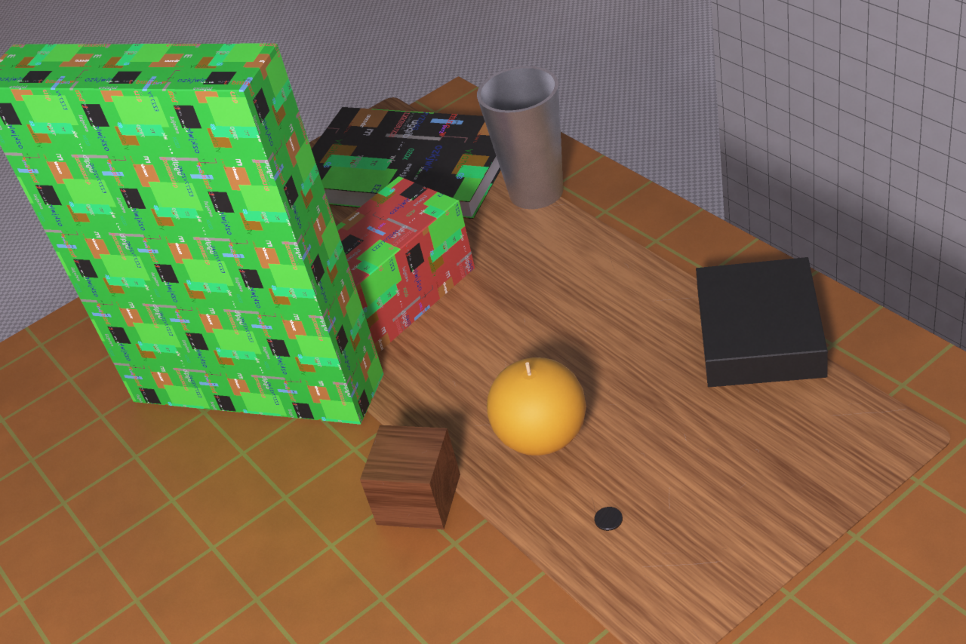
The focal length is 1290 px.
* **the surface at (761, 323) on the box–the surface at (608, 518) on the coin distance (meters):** 0.184
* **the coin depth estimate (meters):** 0.833
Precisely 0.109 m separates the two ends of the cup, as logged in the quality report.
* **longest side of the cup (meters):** 0.109
